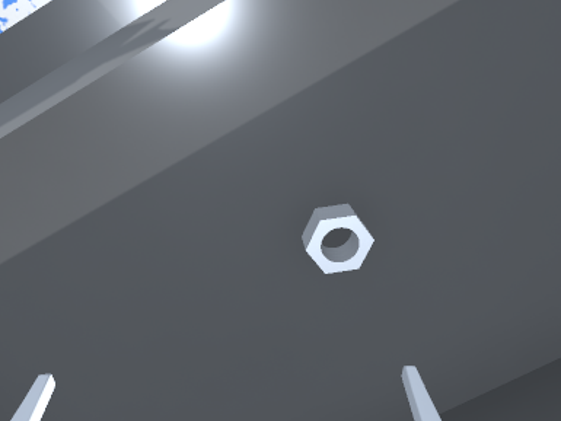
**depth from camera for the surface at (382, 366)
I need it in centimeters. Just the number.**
17.9

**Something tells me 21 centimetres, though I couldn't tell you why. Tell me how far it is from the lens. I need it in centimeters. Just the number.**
17.9

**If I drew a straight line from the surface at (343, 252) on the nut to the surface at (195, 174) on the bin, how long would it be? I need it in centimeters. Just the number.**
5.5

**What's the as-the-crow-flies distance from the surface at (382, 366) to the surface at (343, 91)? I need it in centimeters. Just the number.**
10.8

